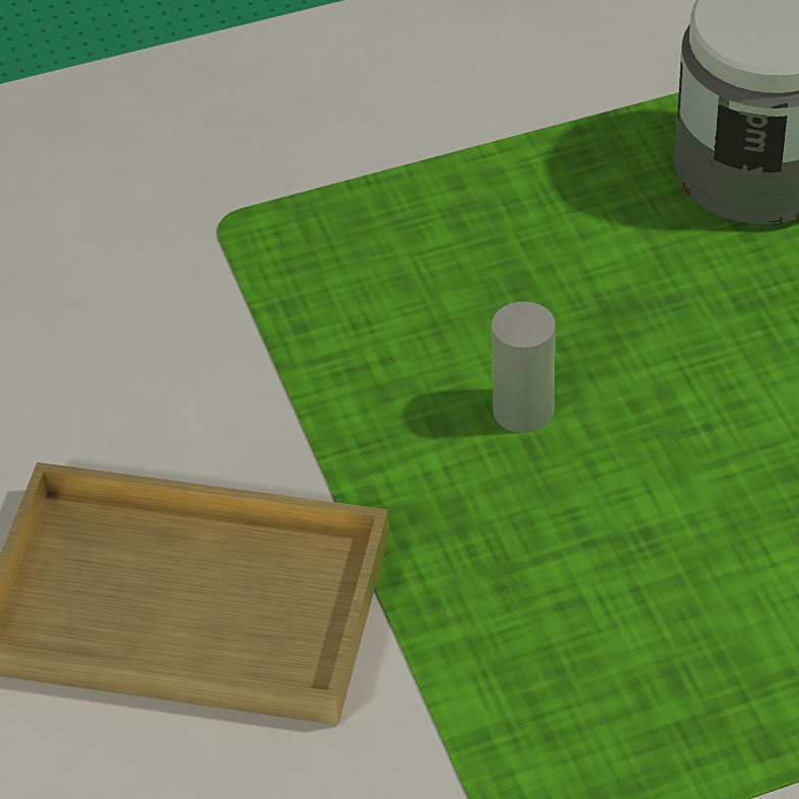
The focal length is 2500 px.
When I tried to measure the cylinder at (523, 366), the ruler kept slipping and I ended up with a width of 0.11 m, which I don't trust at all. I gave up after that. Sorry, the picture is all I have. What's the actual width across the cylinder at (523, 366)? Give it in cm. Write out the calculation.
Depth ~ 115.2 cm
Edges: (493, 367), (554, 367)
Apparent size = 554 - 493 = 61 px
True size = depth * apparent size / focal length = 115.2 * 61 / 2500 = 2.8 cm
